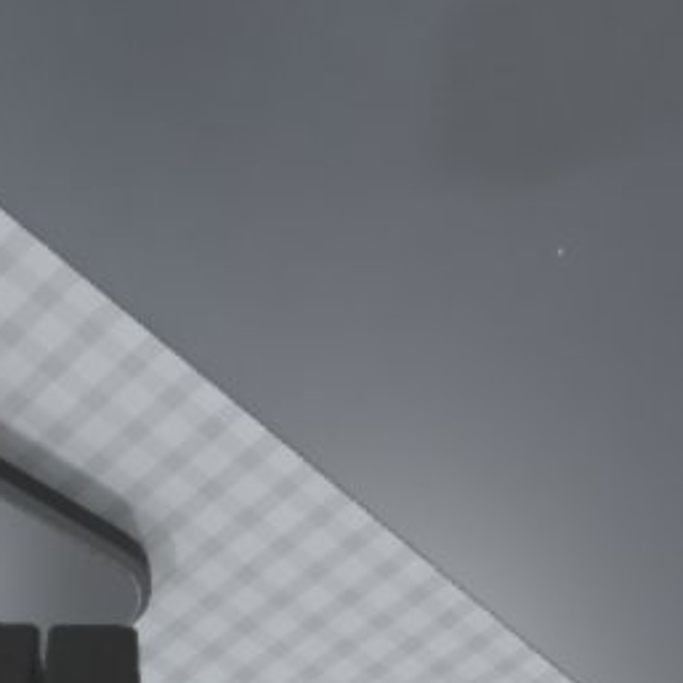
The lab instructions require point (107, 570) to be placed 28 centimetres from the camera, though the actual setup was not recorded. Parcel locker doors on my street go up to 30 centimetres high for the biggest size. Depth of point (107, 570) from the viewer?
18.4 centimetres
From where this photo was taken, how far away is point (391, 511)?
19.7 centimetres
